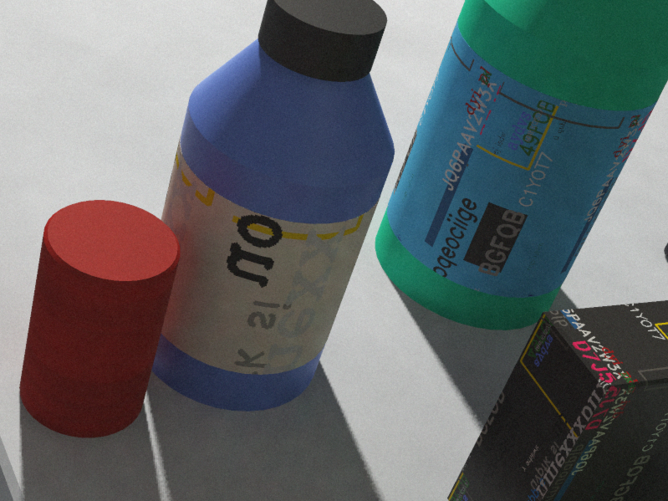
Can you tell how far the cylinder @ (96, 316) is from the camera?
Approximately 270 mm.

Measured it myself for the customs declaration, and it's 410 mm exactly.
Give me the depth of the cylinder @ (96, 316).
410 mm.

